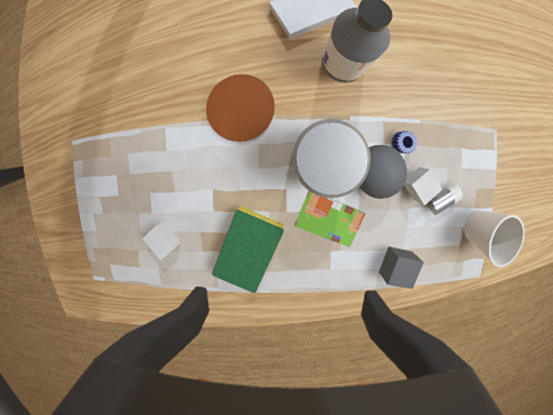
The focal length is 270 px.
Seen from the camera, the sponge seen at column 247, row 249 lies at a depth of 351 millimetres.
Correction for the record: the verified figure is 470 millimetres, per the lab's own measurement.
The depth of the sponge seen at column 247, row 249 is 470 millimetres.
